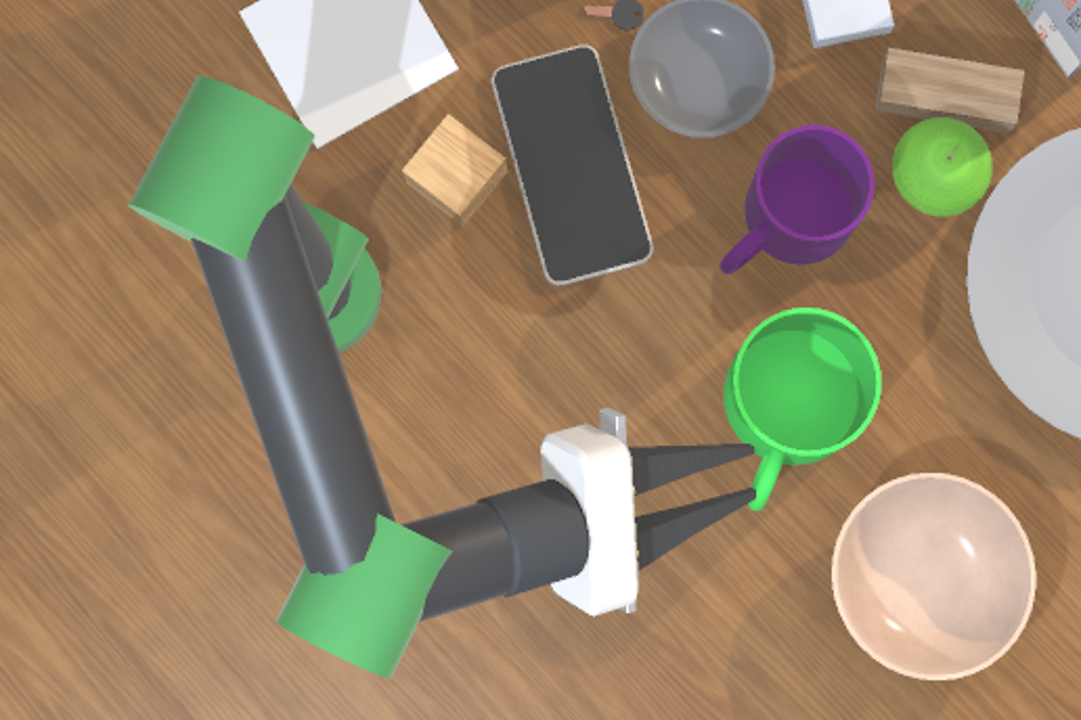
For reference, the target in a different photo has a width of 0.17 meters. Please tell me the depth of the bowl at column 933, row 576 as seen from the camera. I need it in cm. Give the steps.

Real size: about 12.4 cm
Edges: (832, 576), (1033, 576)
Size in the image = 1033 - 832 = 201 px
Focal length: about 2320 px
Depth = focal length * real size / size in the image = 2320 * 12.4 / 201 = 143.1 cm
